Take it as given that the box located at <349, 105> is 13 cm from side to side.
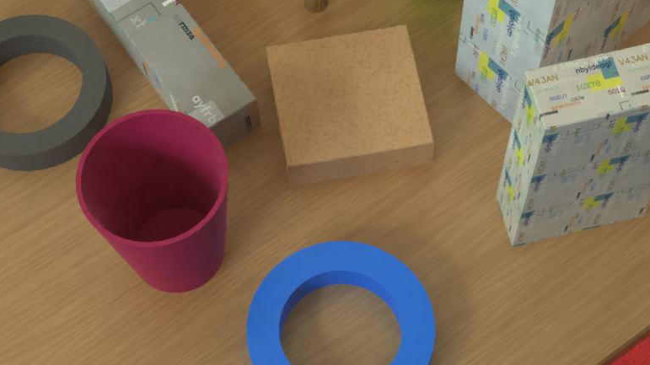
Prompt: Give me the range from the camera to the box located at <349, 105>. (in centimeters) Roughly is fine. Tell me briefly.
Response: The box located at <349, 105> has a depth from the camera of 110 cm.

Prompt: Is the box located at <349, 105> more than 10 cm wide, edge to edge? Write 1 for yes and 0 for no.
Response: 1

